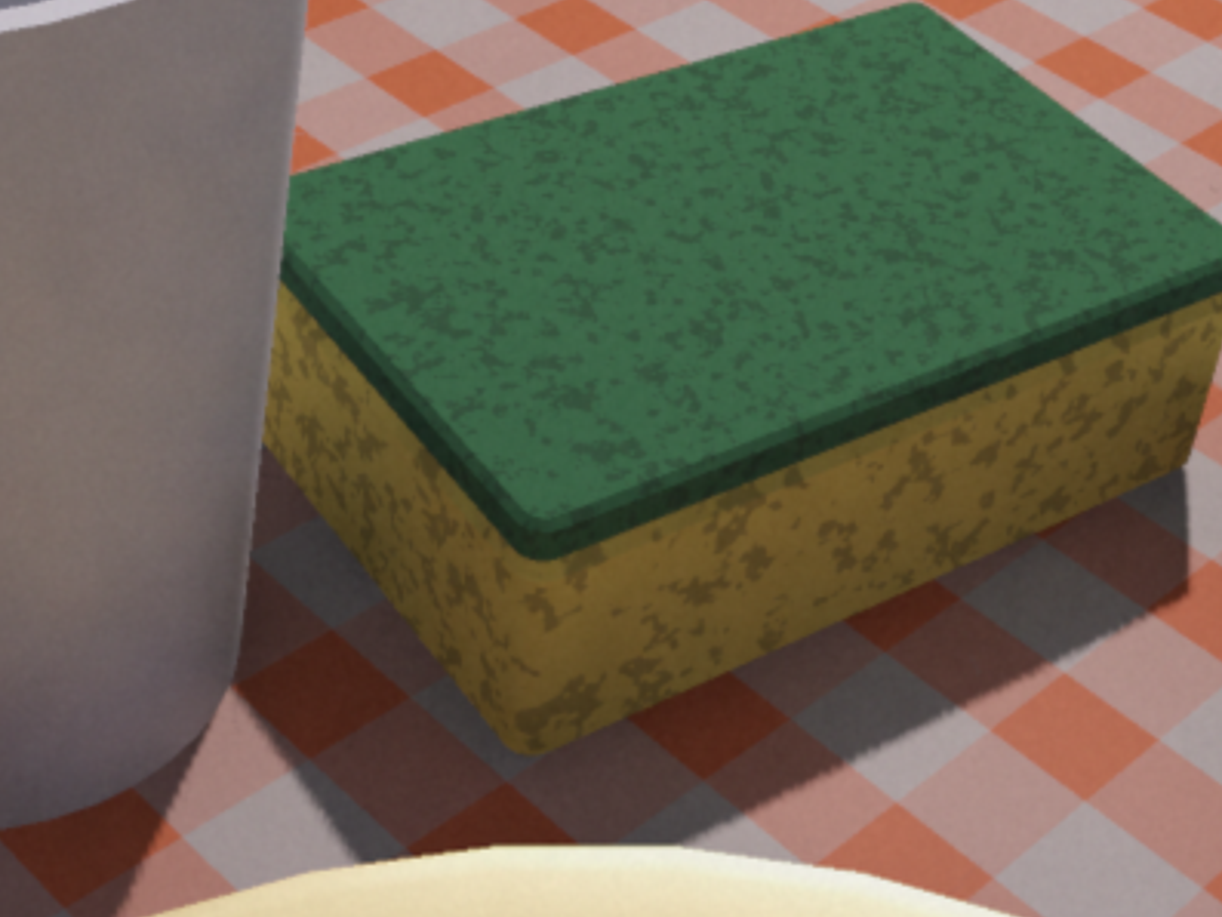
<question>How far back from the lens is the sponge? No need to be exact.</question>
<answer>around 25 cm</answer>
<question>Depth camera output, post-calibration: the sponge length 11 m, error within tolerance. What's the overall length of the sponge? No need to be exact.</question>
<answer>11 m can't be right. It looks like about 11 cm.</answer>
